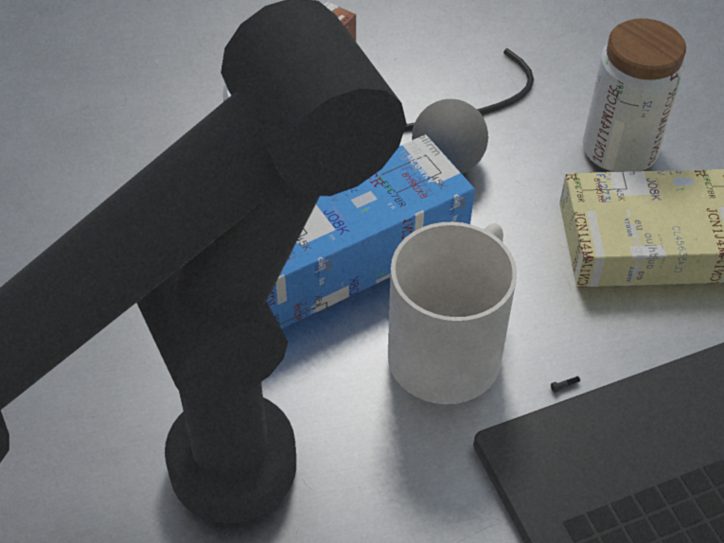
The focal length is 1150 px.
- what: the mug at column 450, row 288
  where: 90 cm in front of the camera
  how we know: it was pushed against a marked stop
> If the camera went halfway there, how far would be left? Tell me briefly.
It works out to 45 cm.
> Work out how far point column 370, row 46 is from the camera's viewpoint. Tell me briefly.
The depth of point column 370, row 46 is 112.6 cm.
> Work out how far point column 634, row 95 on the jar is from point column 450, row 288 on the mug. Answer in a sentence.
The 3D distance between point column 634, row 95 on the jar and point column 450, row 288 on the mug comes to 22.6 cm.
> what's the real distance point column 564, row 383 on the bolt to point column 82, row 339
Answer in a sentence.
As the crow flies, point column 564, row 383 on the bolt to point column 82, row 339 is 39.8 cm.
